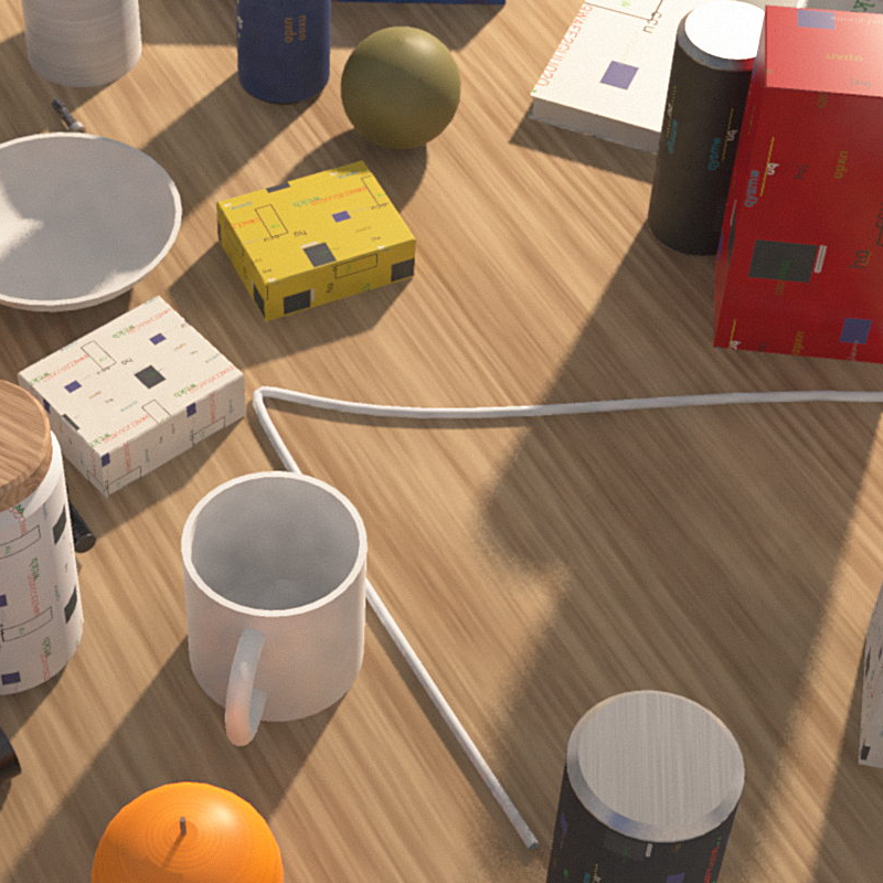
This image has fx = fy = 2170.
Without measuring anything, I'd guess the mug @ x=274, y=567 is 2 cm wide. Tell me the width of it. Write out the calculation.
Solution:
Depth ≈ 93.3 cm
Opposite edges: (187, 608), (364, 608)
Apparent size = 364 − 187 = 177 px
Physical size = depth × apparent size / focal length = 93.3 × 177 / 2170 = 7.6 cm
